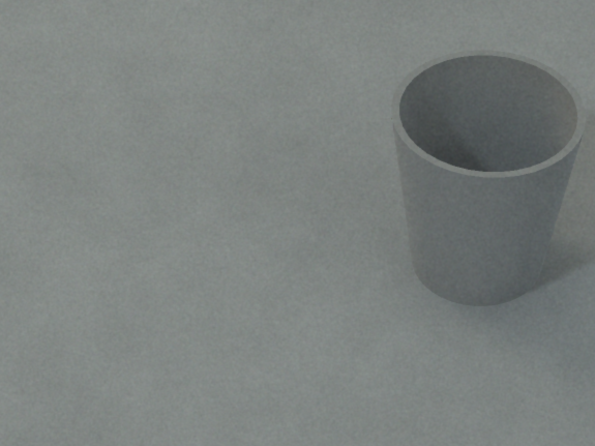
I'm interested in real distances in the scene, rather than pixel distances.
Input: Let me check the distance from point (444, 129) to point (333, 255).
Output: 0.065 m
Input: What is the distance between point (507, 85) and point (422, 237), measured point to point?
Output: 0.067 m
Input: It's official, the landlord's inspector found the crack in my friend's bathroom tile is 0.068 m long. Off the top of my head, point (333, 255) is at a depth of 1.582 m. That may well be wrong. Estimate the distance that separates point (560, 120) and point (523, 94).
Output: 0.02 m
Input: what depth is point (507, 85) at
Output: 1.056 m
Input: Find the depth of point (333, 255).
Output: 1.079 m
